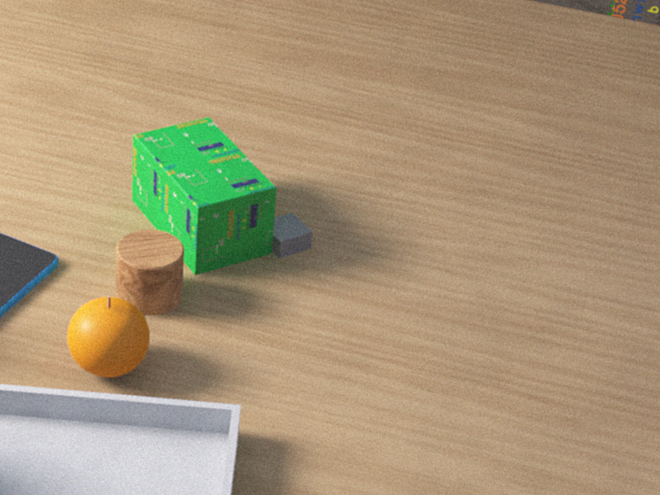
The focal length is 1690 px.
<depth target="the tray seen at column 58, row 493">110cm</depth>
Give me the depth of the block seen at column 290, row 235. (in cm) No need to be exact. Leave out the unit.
133

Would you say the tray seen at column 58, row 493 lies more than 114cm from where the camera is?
no

